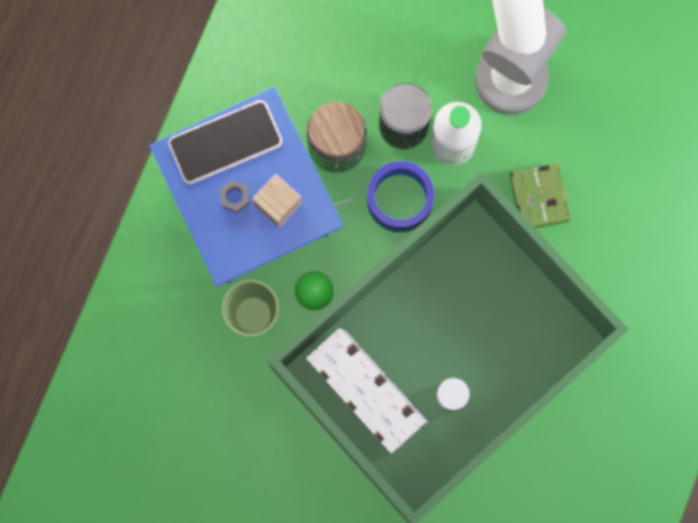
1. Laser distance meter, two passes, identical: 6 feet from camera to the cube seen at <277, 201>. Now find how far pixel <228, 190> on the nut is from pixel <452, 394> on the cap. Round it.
Around 1 foot
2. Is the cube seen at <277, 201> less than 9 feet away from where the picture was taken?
Yep
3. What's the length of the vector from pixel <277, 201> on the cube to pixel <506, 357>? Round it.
Around 1 foot
